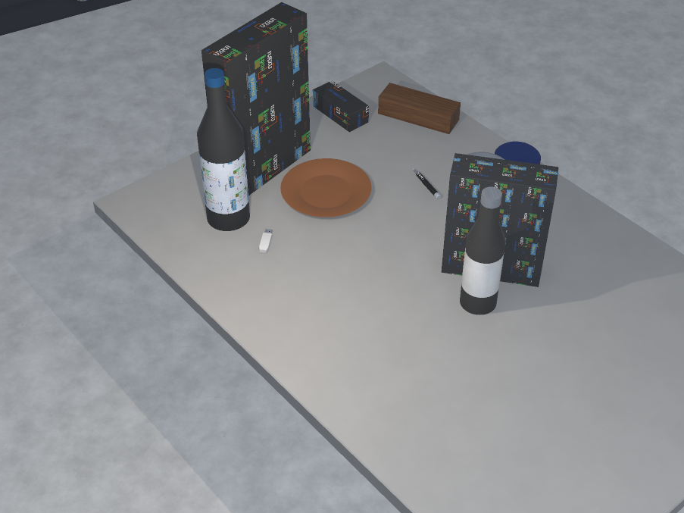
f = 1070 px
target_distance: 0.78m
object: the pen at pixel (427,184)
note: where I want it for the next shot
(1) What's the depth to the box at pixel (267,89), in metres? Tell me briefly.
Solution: Looks like 1.82 m.
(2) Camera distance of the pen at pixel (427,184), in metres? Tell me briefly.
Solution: About 1.93 m.
